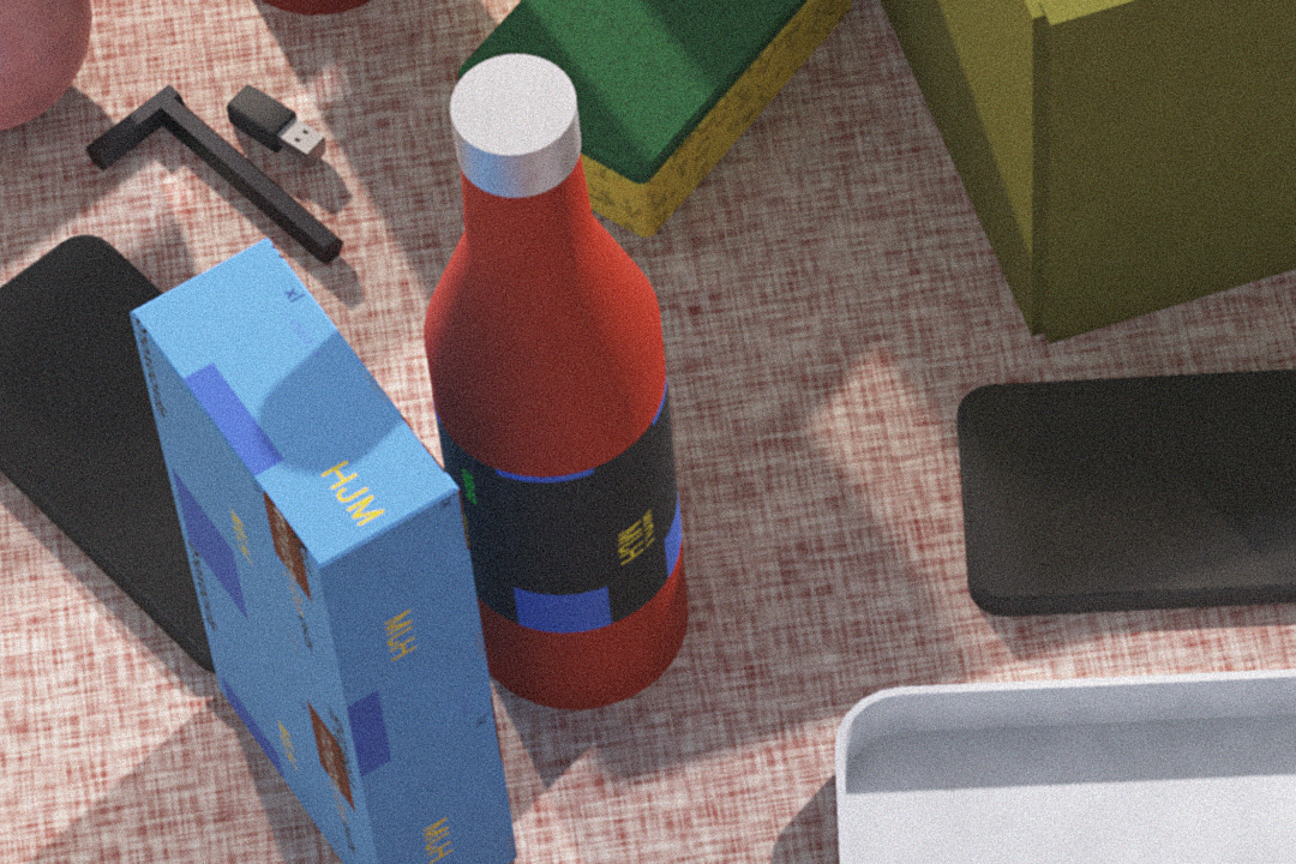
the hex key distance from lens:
5 feet
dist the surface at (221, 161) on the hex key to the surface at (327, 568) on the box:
1 foot
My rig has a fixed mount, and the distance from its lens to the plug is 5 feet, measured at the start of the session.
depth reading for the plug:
5 feet
